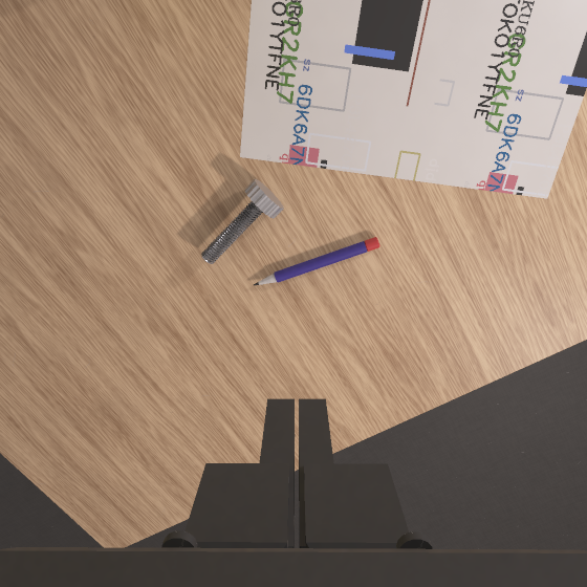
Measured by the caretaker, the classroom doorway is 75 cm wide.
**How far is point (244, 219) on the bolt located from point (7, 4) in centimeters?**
About 27 cm, straight-line.

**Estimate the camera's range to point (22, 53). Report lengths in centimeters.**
The camera is 36 cm from point (22, 53).

